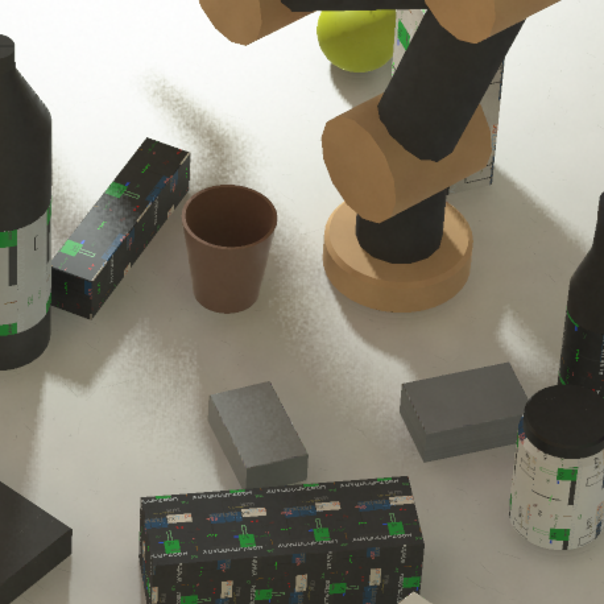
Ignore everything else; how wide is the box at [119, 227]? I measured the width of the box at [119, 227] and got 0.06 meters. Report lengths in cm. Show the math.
Actual size ≈ 6.0 cm, as given
Answer: 6.0 cm
